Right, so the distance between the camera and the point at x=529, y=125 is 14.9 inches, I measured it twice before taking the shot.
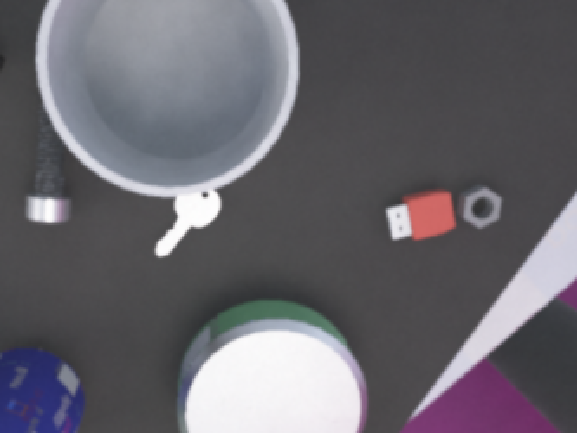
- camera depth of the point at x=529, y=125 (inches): 14.9
